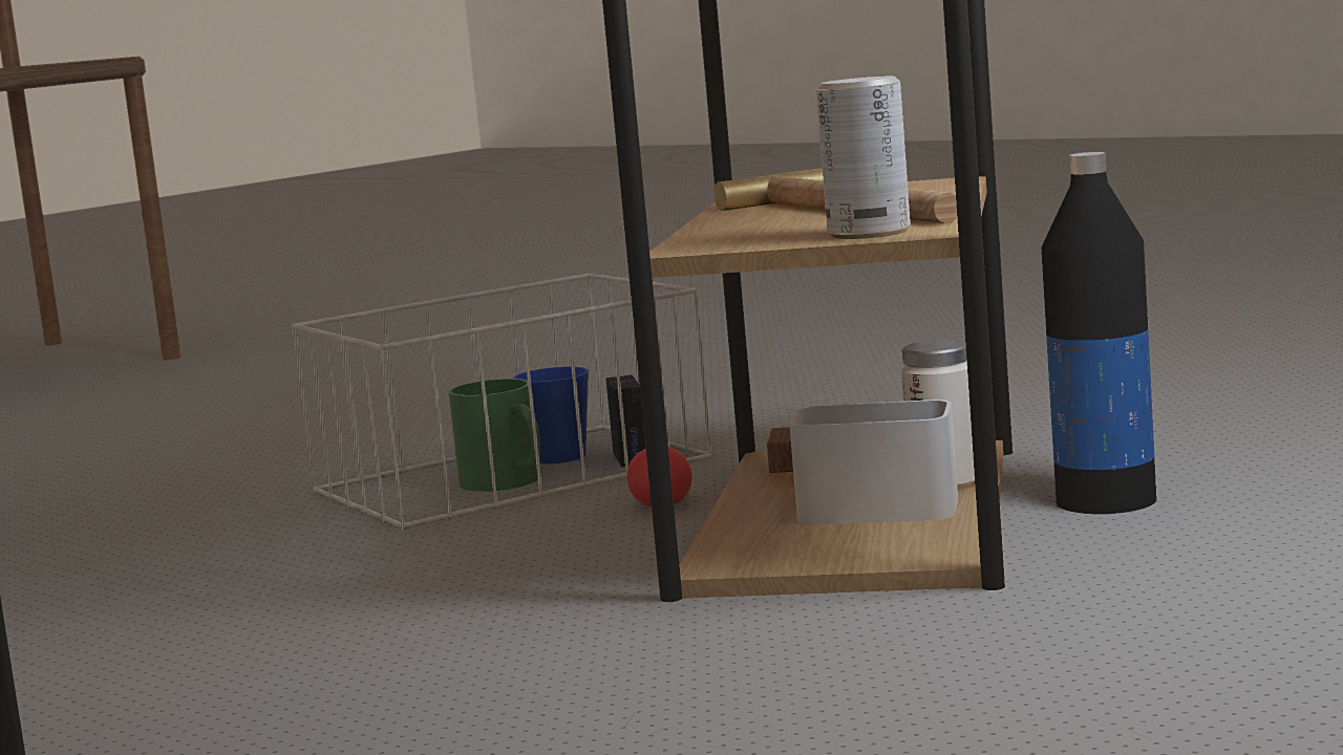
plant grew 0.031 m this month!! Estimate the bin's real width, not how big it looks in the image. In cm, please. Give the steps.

Depth ~ 176.6 cm
Edges: (793, 466), (955, 459)
Size in pixels = sqrt((955 - 793)**2 + (466 - 459)**2) = 162 px
Focal length ~ 2040 px
Real size = depth * size in pixels / focal length = 176.6 * 162 / 2040 = 14.0 cm
